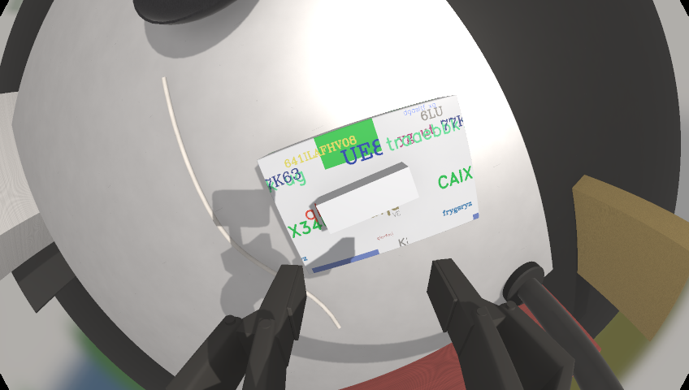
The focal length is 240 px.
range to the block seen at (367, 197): 20.7 centimeters
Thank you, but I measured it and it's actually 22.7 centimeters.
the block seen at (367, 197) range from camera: 22.7 centimeters
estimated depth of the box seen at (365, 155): 24 centimeters
